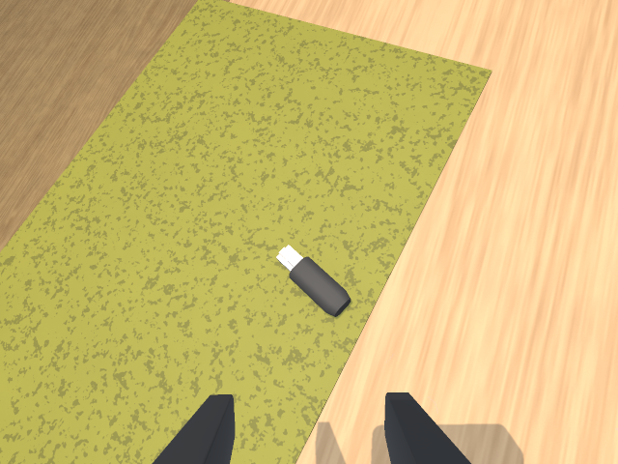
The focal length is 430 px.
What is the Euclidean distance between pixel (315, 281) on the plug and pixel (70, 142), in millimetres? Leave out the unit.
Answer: 1641
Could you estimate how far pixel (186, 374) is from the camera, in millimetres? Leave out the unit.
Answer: 267
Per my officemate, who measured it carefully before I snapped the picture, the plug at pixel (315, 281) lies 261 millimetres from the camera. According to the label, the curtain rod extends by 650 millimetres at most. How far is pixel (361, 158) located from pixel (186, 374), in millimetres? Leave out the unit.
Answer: 185
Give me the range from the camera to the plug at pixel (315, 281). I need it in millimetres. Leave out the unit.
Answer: 261
